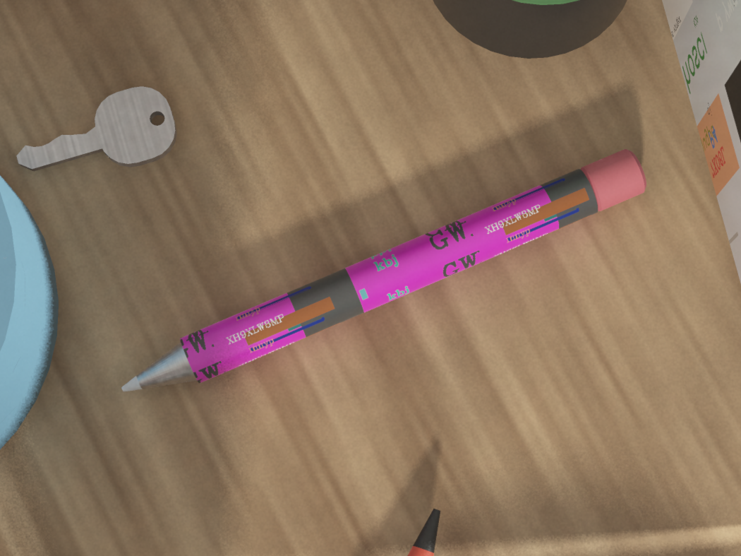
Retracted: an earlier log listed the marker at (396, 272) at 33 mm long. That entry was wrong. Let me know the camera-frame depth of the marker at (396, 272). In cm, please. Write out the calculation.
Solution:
Physical size ≈ 14.6 cm
Edge pixels: (122, 389), (641, 167)
Size in pixels = √((641 − 122)² + (389 − 167)²) = 564 px
Focal length ≈ 1570 px
Depth = focal length × physical size ÷ size in pixels = 1570 × 14.6 ÷ 564 = 40.6 cm
